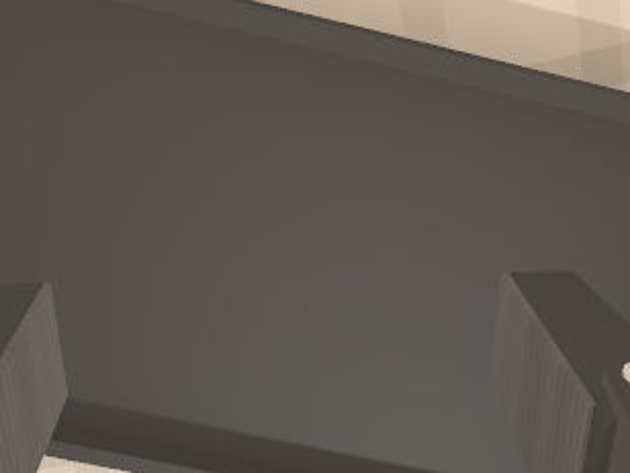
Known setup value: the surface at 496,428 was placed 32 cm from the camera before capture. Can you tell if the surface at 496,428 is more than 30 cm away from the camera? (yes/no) yes
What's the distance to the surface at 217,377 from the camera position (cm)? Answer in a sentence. The depth is 30 cm.
